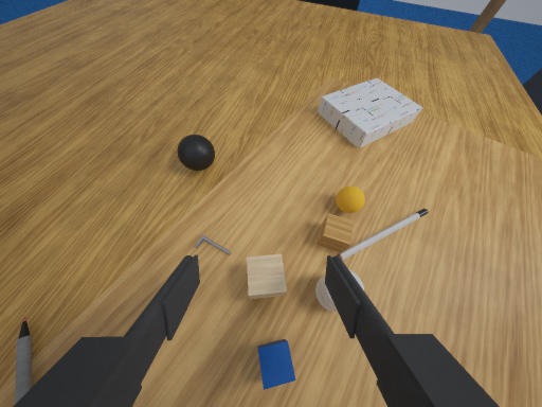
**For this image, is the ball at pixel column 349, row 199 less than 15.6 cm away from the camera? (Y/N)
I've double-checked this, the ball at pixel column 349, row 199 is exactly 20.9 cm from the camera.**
N

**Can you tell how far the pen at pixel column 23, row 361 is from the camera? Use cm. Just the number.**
14.5

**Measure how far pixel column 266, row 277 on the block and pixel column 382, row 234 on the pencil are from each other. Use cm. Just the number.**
13.6

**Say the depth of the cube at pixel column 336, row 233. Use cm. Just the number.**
18.9

